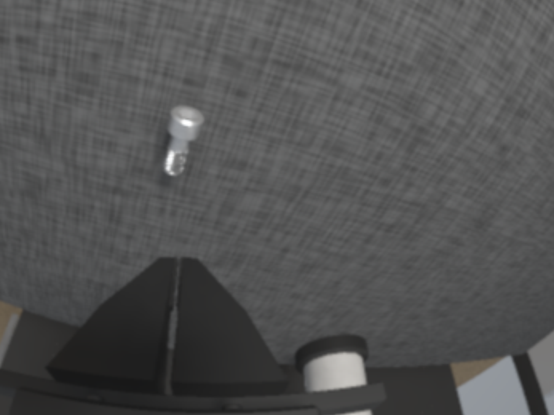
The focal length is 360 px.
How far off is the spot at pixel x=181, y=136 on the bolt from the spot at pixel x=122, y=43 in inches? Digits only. 2.3
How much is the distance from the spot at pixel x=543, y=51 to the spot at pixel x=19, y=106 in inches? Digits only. 13.6
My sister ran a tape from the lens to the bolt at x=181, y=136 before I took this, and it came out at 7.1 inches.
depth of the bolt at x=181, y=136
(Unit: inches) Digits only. 7.1
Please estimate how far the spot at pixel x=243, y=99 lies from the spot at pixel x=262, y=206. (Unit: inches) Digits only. 3.2
